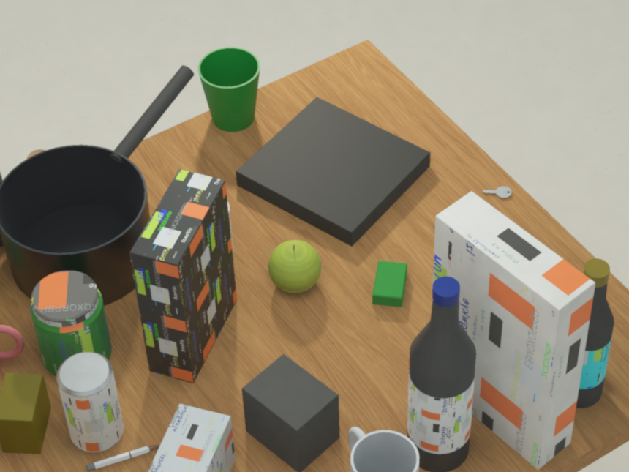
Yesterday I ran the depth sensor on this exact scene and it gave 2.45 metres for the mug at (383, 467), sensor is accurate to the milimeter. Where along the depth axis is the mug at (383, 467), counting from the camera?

2.45 metres

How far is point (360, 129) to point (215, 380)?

0.6 metres

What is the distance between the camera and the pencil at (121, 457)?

2.5 metres

